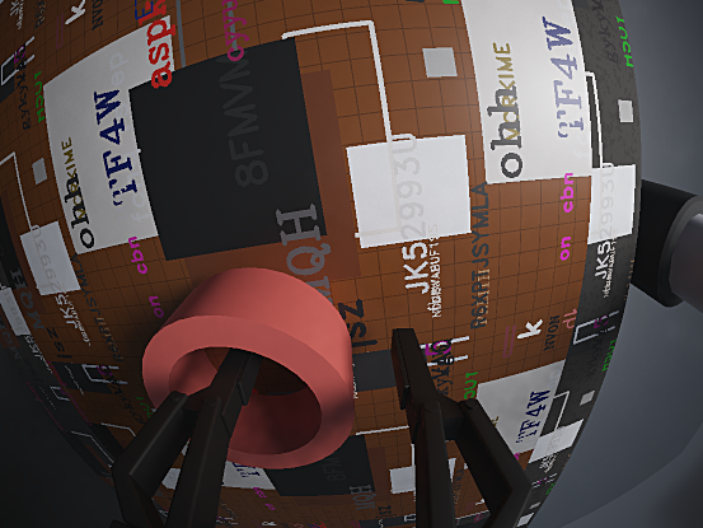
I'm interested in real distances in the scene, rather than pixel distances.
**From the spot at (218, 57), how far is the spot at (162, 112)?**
About 1.5 in

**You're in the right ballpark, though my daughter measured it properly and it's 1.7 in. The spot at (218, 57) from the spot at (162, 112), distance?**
1.7 in

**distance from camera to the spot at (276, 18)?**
About 5 in

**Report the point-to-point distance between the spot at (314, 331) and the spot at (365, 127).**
About 4 in

